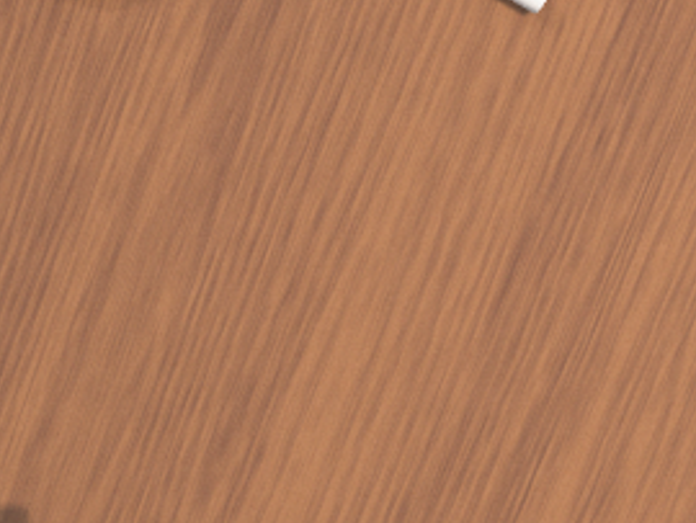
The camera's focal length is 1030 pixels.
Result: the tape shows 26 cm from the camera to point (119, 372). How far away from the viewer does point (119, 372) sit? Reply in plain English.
The camera sees point (119, 372) at a depth of 26 cm.
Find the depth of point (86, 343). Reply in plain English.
The scene depth at point (86, 343) is 25.8 cm.
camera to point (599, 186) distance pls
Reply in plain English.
The depth of point (599, 186) is 26.4 cm.
